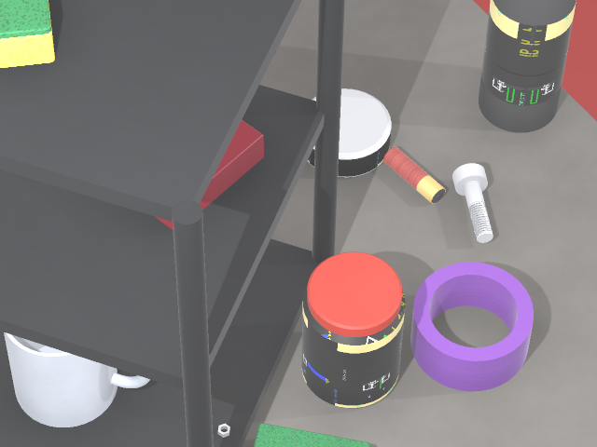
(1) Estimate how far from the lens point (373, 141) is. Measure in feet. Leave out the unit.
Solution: 6.2
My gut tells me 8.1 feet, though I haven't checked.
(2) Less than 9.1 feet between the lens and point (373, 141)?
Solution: yes
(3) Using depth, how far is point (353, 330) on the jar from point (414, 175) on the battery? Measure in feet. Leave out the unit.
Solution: 0.9
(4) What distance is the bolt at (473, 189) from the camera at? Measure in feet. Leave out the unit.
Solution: 6.1
